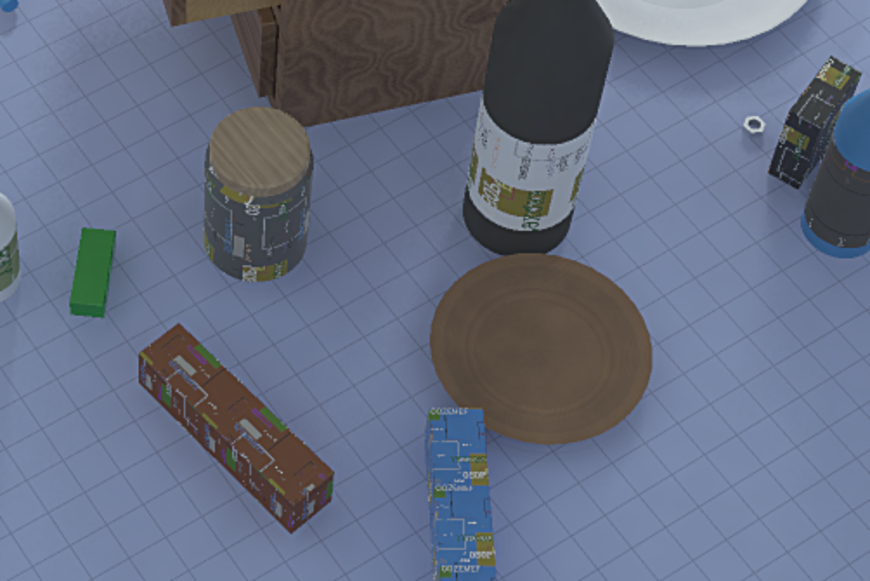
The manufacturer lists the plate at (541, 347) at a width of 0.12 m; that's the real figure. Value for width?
0.12 m
